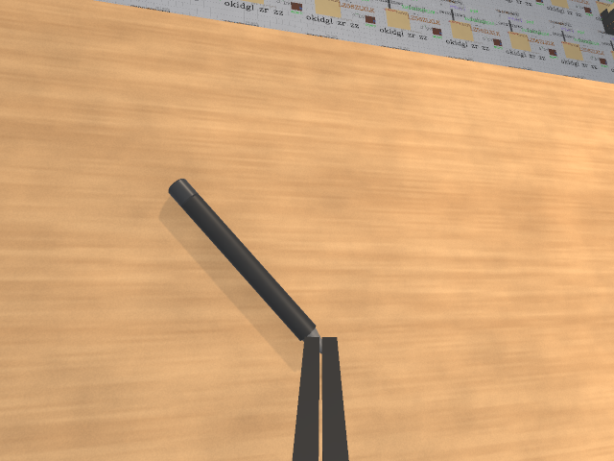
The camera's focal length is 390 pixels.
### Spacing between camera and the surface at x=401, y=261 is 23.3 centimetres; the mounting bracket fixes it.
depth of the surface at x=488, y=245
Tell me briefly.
25.3 centimetres from the camera.

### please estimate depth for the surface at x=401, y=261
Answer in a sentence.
That's 23.3 centimetres.

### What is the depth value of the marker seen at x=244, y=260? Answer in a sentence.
The depth is 19.7 centimetres.

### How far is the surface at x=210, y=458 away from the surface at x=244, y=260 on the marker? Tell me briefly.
Straight line: 9.2 centimetres.

